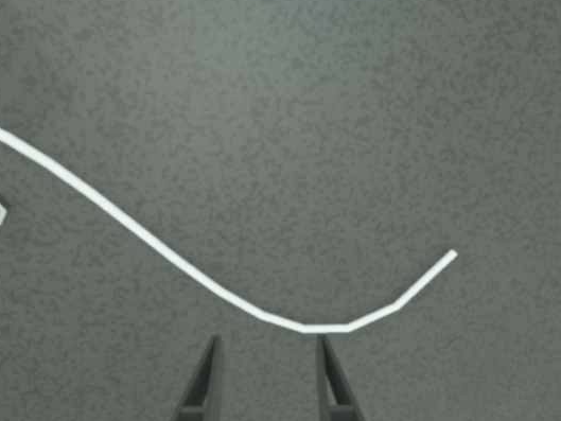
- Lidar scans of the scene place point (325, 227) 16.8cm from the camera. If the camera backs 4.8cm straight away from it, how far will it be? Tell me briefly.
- It works out to 21.6cm.
